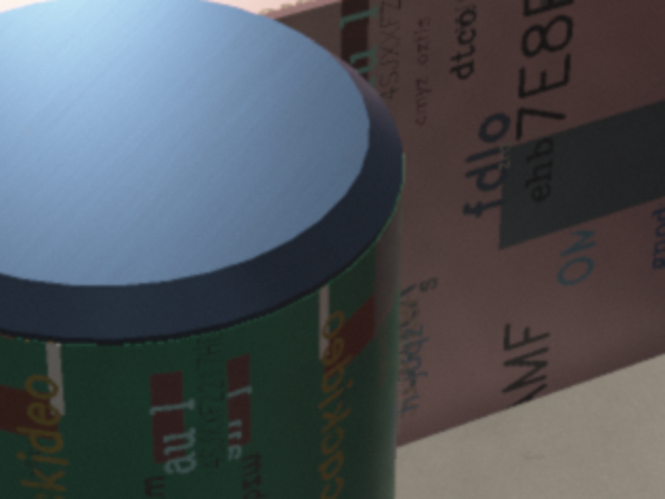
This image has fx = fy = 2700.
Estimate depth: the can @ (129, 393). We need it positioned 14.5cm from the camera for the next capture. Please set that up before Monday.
It's roughly 29.1cm from the lens.
